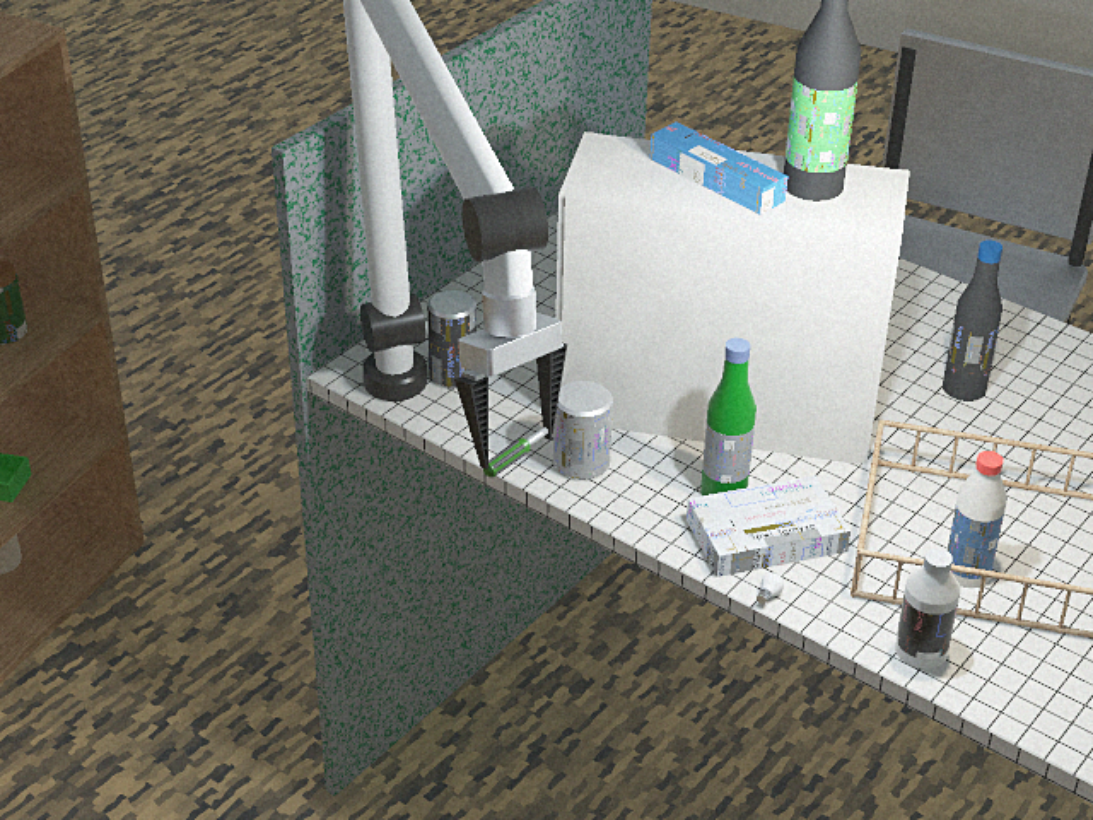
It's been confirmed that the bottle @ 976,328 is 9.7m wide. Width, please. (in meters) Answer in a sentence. About 0.06m, going by the photo. Is 9.7m a typo?
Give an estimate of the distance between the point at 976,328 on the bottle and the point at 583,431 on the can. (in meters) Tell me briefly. Estimated: 0.56m.
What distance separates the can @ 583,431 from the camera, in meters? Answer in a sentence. The can @ 583,431 sits about 2.34m away.
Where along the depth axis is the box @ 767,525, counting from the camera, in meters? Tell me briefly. About 2.28m from the camera.
